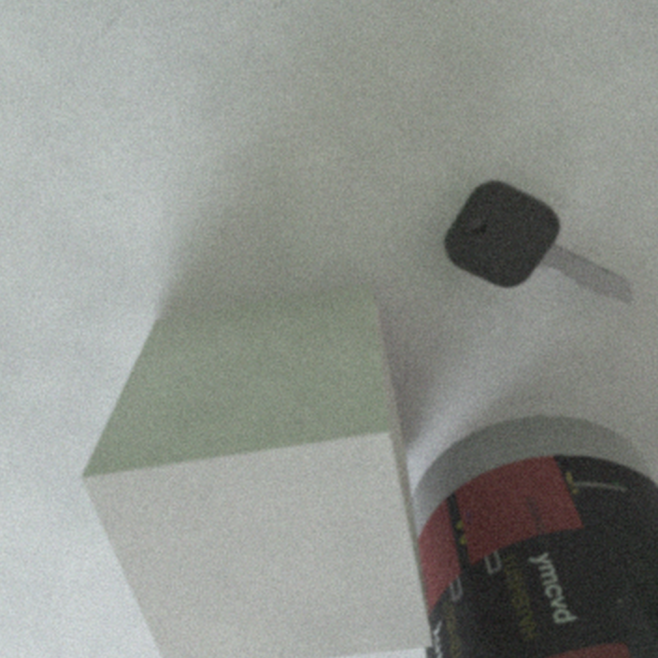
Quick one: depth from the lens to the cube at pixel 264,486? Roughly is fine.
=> 12 centimetres.
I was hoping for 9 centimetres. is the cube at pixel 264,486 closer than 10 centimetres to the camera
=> No.
